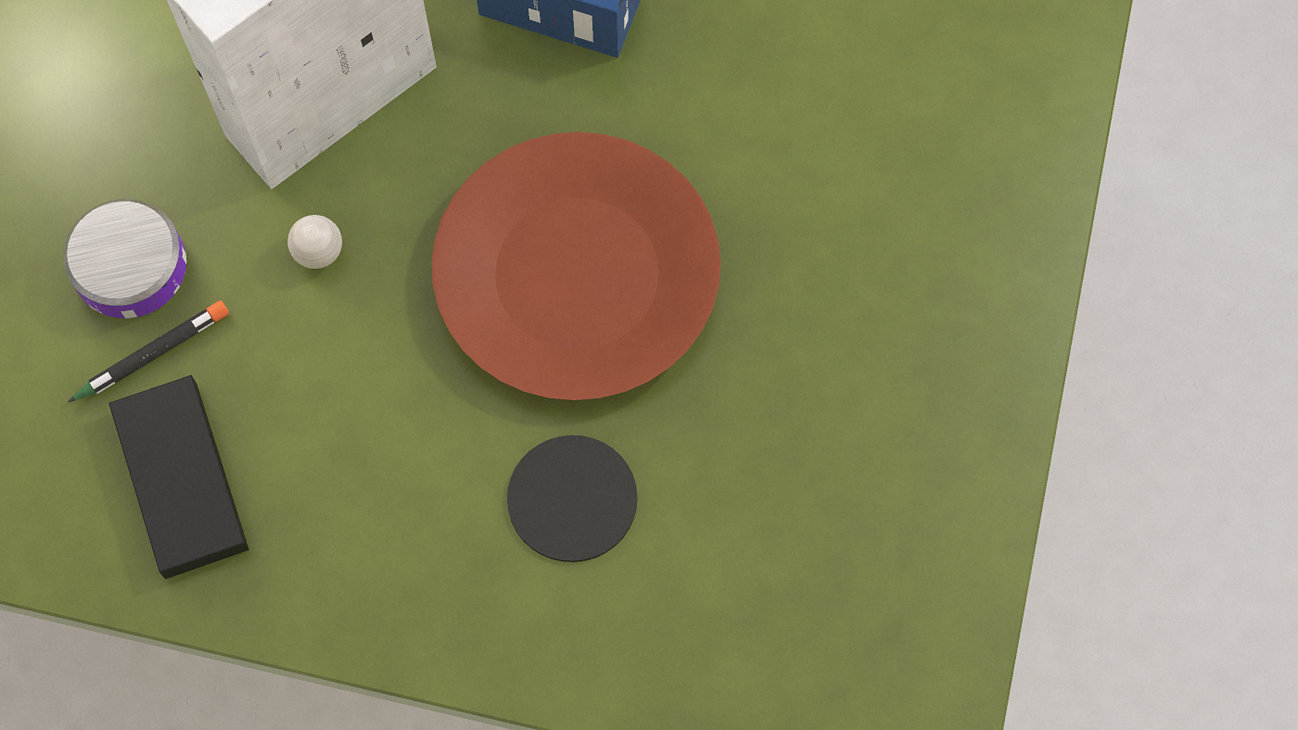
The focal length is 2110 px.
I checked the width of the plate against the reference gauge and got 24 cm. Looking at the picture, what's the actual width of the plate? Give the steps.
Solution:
Physical size ≈ 24.0 cm (from the question)
So the width is 24.0 cm.
